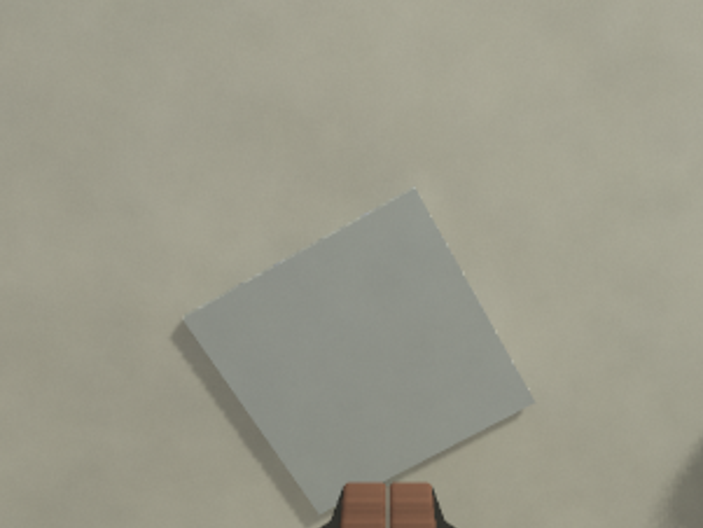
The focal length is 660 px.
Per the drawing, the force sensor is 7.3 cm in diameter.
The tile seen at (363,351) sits 24.5 cm from the camera.
